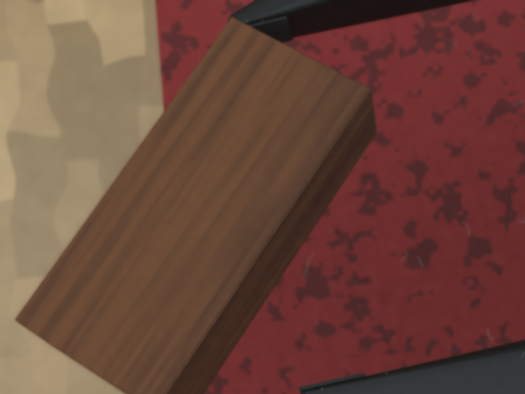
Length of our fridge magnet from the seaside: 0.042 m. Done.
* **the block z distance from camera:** 0.233 m
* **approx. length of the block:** 0.087 m
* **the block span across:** 0.044 m
